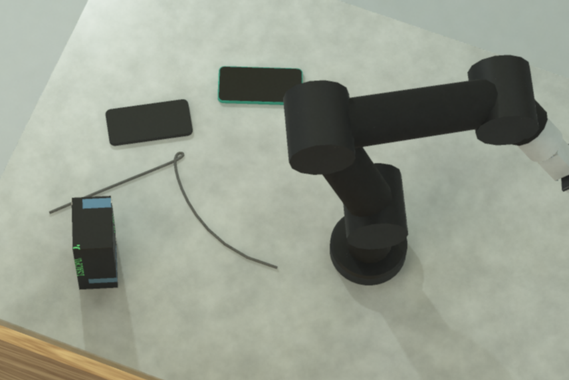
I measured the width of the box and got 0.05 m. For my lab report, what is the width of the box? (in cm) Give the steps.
Real span = 5.0 cm (your figure)
So the width is 5.0 cm.
